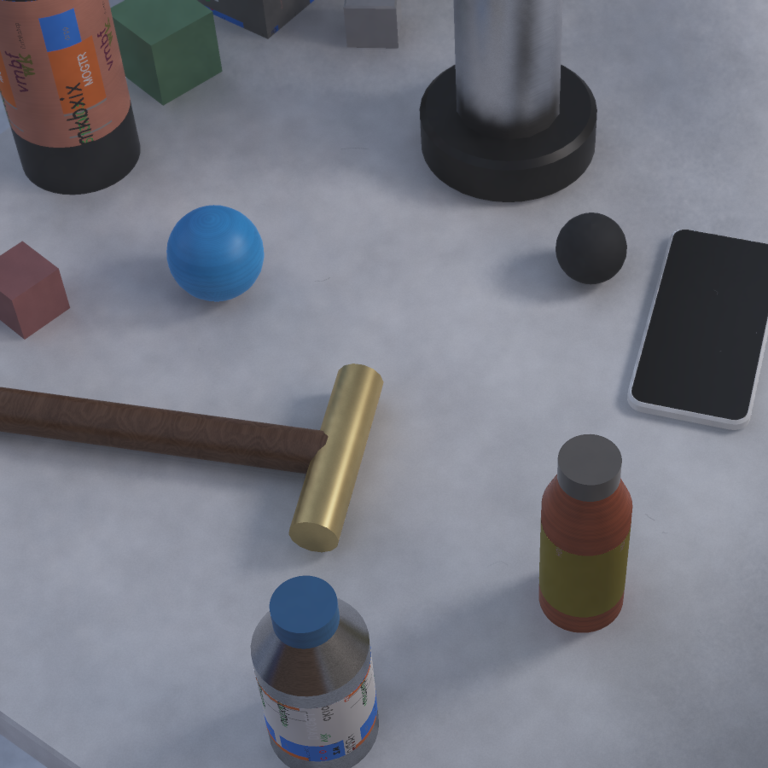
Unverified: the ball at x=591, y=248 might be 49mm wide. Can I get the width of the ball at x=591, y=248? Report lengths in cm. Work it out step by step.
Depth ≈ 99.8 cm
Edges: (555, 248), (626, 248)
Apparent span = 626 - 555 = 71 px
Focal length ≈ 1690 px
True span = depth × apparent span / focal length = 99.8 × 71 / 1690 = 4.2 cm
